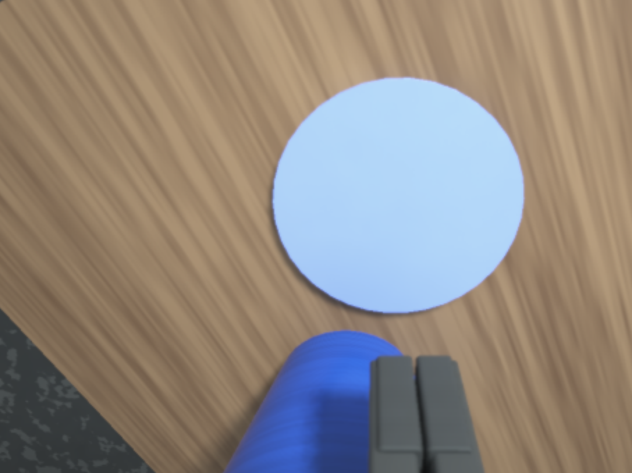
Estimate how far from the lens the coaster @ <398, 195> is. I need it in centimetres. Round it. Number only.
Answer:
16
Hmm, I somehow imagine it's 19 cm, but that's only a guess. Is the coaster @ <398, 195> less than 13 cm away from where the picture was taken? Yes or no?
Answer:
No.
